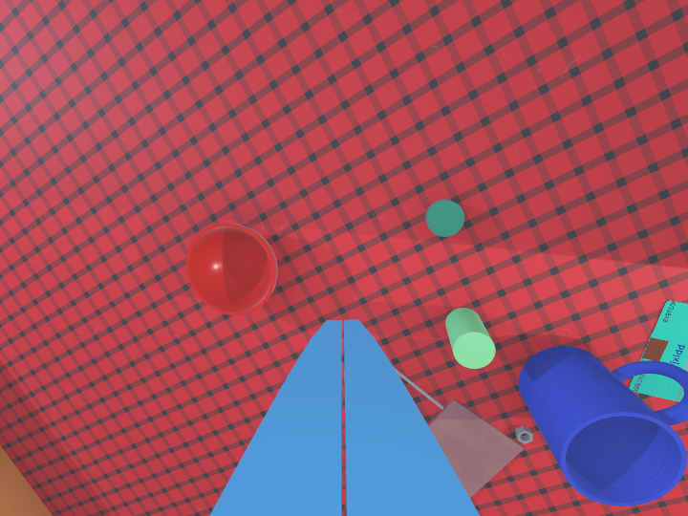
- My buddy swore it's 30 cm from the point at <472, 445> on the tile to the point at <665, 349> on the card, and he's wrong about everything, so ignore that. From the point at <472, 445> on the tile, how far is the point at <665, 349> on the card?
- about 18.6 cm
